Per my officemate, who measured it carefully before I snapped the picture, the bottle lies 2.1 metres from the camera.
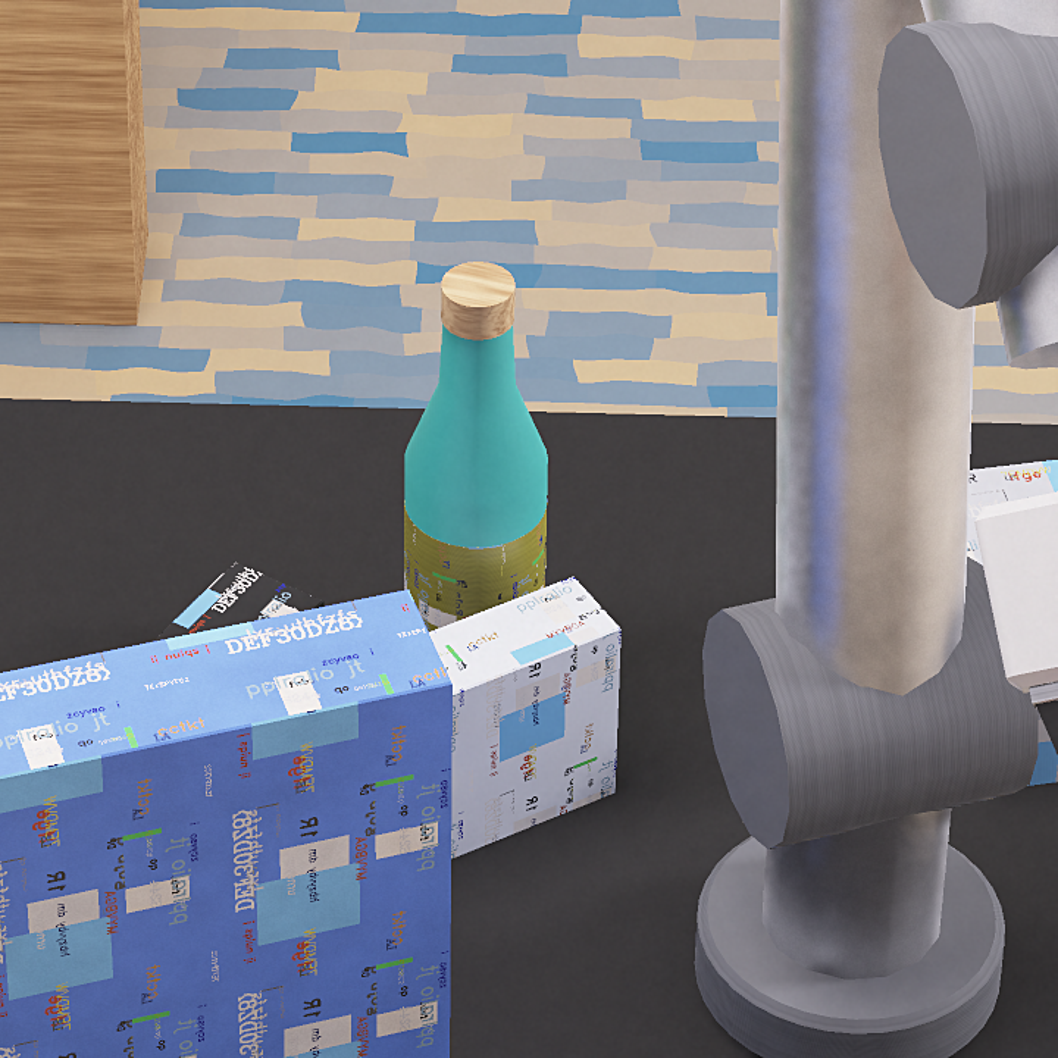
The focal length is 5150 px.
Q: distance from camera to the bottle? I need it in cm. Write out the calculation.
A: Depth = 210.0 cm (given)
No estimate is needed, so the answer is 210.0 cm.
